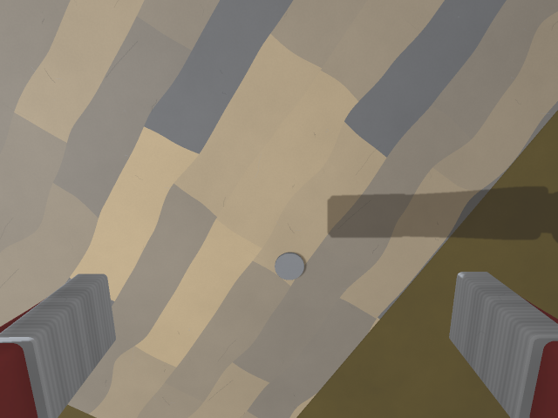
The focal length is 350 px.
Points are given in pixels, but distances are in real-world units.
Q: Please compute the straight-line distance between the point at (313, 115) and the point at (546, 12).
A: Approx. 5.2 inches
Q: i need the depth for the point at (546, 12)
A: Approx. 7.3 inches
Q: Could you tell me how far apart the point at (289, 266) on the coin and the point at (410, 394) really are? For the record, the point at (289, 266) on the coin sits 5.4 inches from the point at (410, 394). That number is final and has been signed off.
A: 5.4 inches
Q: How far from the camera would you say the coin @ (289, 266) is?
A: Approx. 8.6 inches
